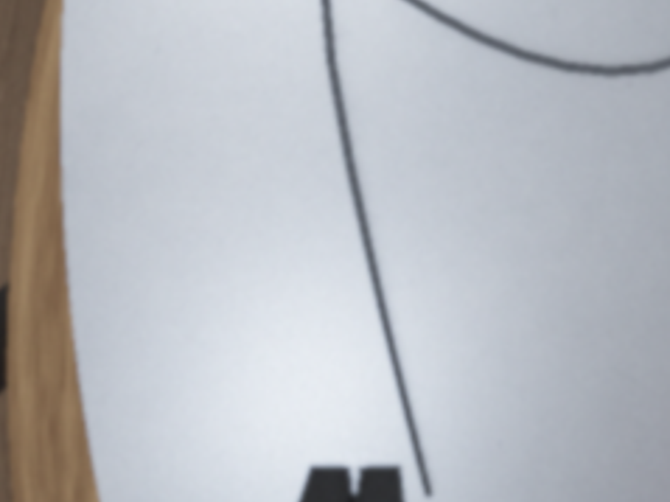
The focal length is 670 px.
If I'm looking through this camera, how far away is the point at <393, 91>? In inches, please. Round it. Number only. 10
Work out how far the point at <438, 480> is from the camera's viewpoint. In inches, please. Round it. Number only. 12
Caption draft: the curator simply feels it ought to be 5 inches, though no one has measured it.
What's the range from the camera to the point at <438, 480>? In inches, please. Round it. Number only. 12
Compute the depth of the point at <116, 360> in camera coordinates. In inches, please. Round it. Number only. 12
